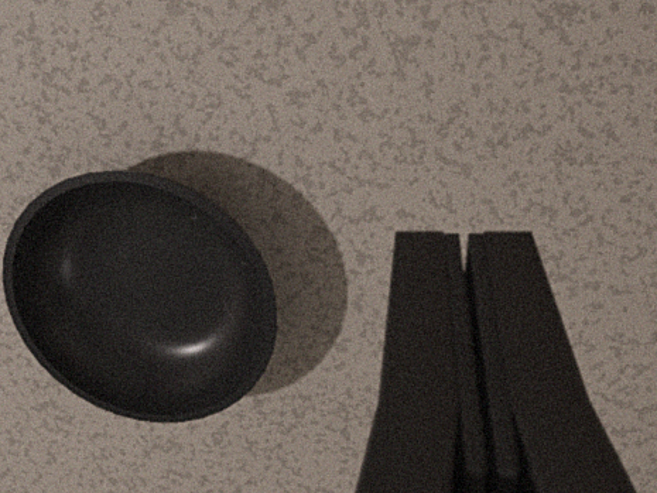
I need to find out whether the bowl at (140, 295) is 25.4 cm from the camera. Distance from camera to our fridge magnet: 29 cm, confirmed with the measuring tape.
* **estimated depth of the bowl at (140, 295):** 24.6 cm
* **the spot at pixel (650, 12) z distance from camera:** 18.6 cm
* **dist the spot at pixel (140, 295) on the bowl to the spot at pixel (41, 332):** 3.1 cm
